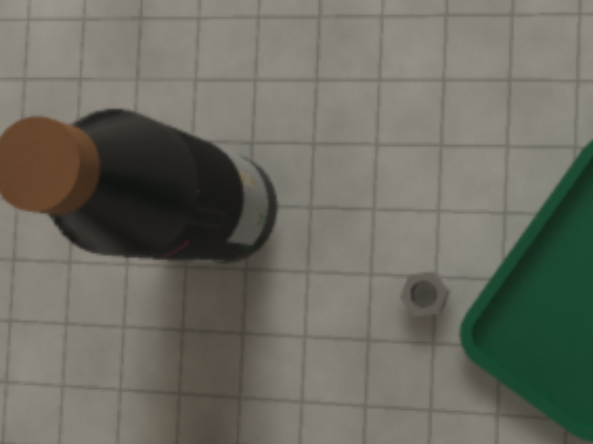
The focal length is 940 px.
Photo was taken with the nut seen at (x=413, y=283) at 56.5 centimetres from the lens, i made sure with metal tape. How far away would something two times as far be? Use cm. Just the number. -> 113
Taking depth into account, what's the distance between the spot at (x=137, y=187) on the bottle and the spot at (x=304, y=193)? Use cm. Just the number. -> 18.1
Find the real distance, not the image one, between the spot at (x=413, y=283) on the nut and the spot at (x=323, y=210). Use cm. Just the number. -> 7.7
